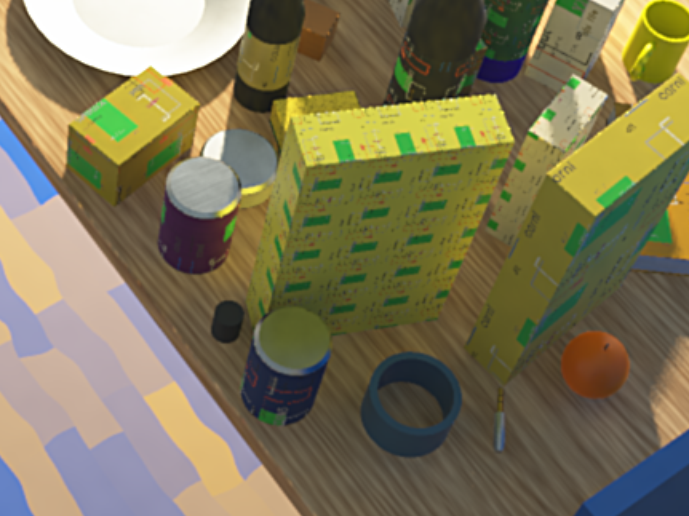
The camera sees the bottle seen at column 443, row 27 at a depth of 5 feet.
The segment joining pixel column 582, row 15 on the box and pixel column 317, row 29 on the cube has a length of 1 foot.
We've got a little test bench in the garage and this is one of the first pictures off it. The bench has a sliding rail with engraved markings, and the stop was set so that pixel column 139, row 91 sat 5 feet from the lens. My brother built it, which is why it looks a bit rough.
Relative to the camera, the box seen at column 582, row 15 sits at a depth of 5 feet.
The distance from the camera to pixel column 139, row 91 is 5 feet.
